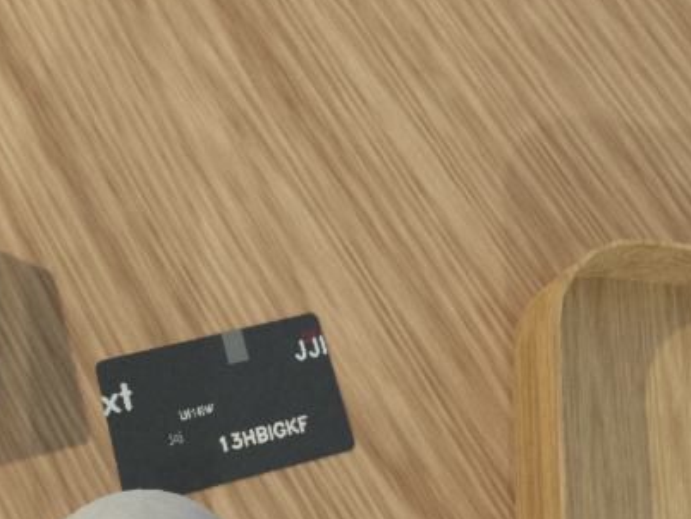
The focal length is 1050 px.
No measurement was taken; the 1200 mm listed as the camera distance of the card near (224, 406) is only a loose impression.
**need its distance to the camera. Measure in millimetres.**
Close to 383 mm.

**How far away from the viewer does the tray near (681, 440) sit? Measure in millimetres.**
Somewhere near 416 mm.

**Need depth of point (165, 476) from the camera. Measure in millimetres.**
Around 370 mm.

